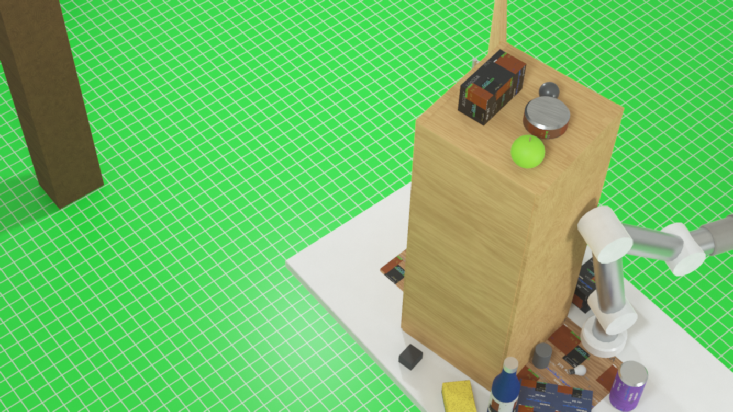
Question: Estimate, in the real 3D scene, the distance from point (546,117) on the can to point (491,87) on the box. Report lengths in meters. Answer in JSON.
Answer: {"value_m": 0.12}

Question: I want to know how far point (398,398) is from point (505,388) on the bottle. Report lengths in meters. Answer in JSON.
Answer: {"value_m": 0.96}

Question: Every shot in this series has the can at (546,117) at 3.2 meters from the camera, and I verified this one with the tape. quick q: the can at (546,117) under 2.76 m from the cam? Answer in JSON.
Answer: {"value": false}

